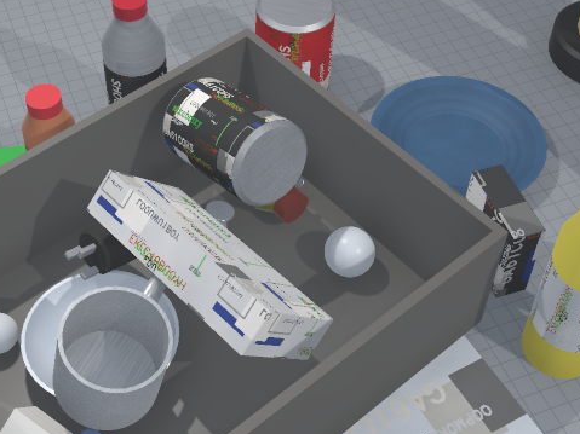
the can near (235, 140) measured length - 12.5 cm
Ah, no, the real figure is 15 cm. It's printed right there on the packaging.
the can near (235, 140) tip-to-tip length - 15 cm
